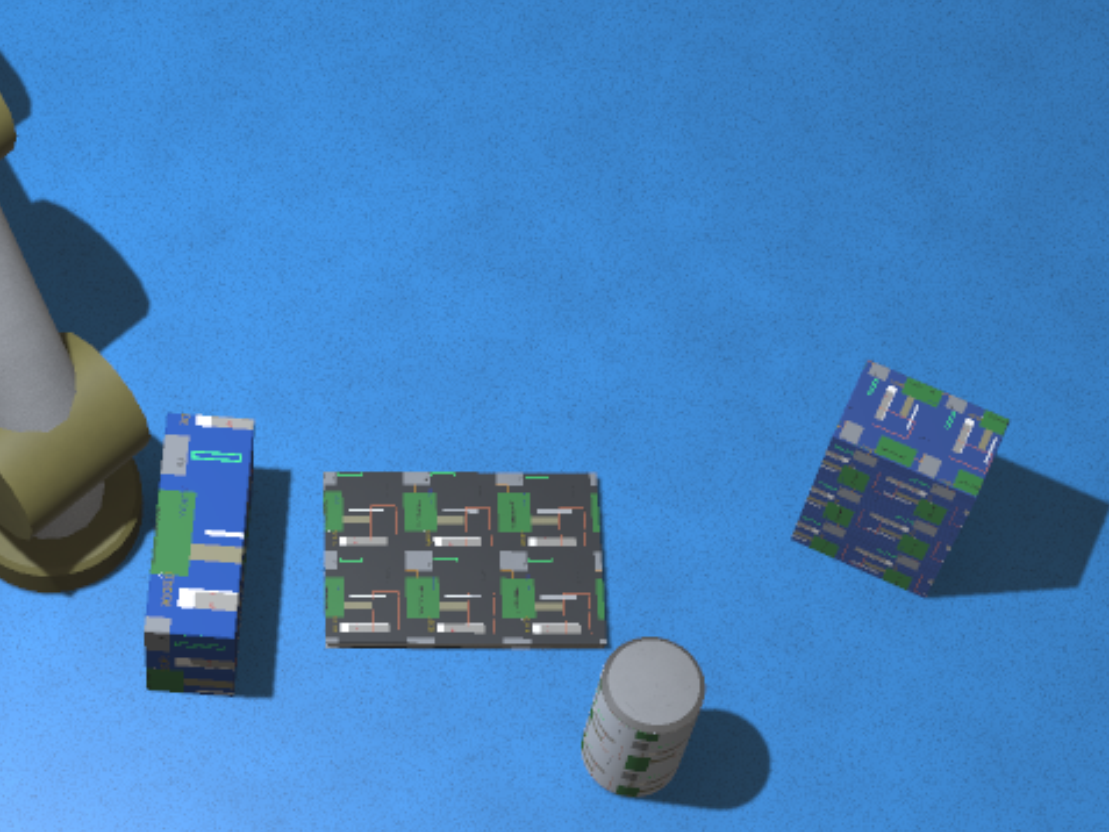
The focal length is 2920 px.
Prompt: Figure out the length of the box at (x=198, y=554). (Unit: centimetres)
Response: 18 centimeters

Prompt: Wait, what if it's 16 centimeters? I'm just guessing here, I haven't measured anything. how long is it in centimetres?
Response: 18 centimeters

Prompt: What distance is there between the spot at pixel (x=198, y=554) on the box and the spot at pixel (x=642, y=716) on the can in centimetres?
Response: 31 centimeters

